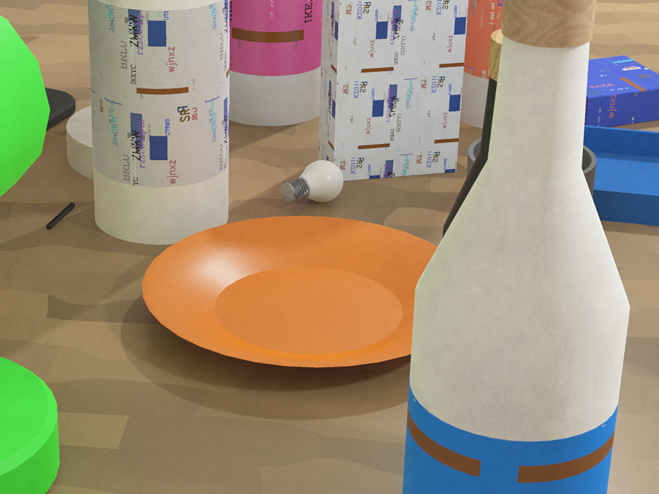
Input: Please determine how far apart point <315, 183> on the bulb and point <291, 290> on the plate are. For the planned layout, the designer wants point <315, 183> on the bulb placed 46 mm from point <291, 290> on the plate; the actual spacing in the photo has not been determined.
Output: 131 mm
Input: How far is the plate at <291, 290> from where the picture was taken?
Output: 977 mm
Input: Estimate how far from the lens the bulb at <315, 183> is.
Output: 1088 mm
